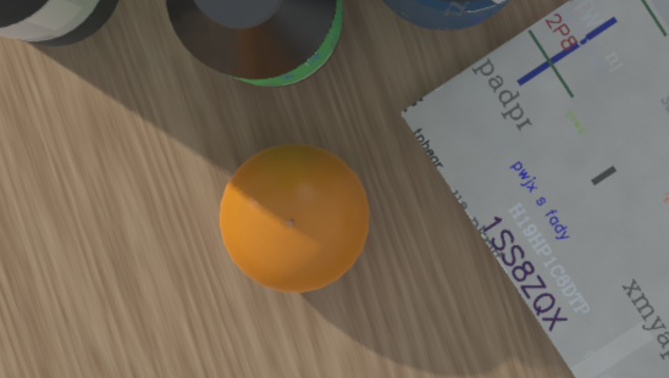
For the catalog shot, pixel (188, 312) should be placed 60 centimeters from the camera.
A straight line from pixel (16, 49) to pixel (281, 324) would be 16.4 centimeters long.
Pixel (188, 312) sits 66.5 centimeters from the camera.
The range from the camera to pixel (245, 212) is 61 centimeters.
